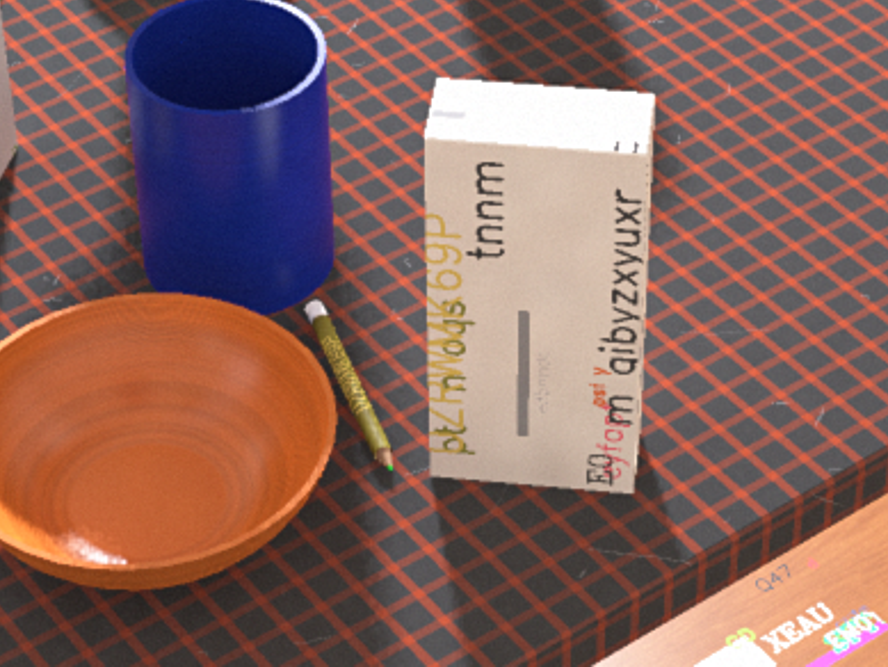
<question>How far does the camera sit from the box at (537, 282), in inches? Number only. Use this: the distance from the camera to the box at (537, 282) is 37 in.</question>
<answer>37</answer>
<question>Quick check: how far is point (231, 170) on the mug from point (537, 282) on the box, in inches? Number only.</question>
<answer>5</answer>
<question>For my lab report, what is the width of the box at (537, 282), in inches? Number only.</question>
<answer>3</answer>
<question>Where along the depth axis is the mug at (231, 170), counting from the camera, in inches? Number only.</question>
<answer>40</answer>
